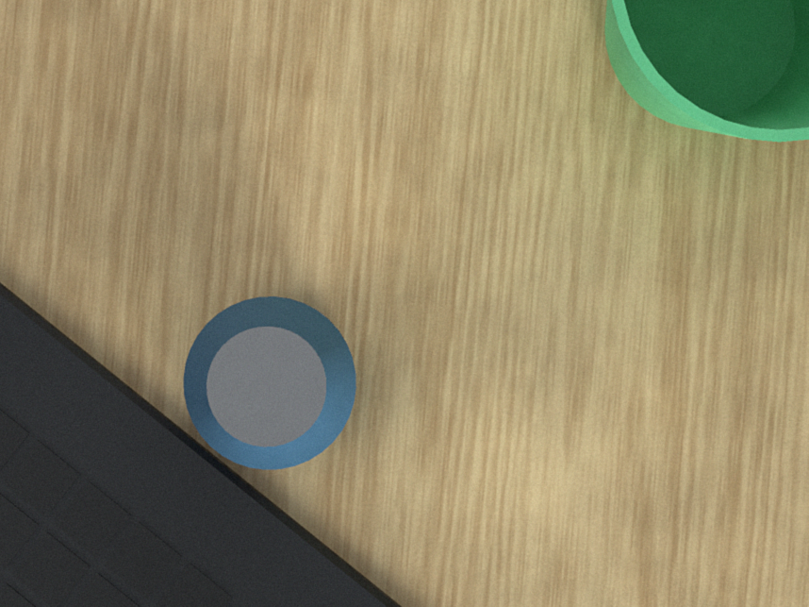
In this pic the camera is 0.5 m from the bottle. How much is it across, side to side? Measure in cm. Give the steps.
Depth ≈ 50.0 cm, as given
Edge pixels: (208, 444), (330, 322)
Apparent span = sqrt((330 - 208)^2 + (444 - 322)^2) = 173 px
Focal length ≈ 2190 px
True span = depth * apparent span / focal length = 50.0 * 173 / 2190 = 3.9 cm
